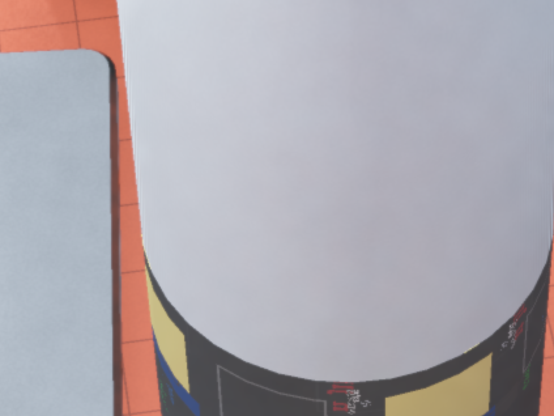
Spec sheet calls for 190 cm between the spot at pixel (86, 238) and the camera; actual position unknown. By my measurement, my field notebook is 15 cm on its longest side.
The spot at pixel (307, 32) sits 53.3 cm from the camera.
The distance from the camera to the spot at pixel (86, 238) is 80.4 cm.
